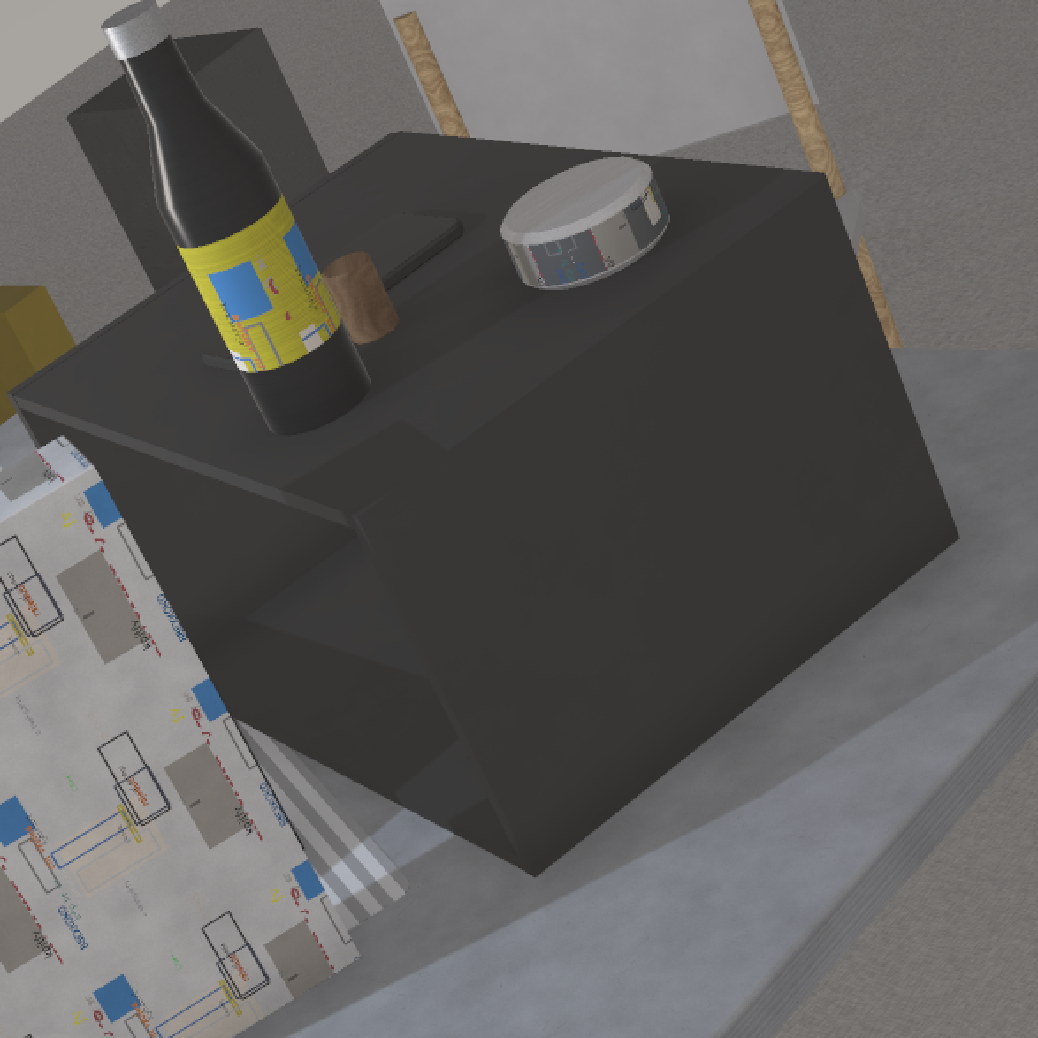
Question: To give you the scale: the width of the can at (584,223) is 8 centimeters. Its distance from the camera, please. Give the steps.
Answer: Physical span ≈ 8.0 cm (from the question)
Edges: (512, 255), (659, 191)
Span in the image = √((659 − 512)² + (255 − 191)²) = 160 px
Focal length ≈ 2560 px
Depth = focal length × physical span / span in the image = 2560 × 8.0 / 160 = 128.0 cm
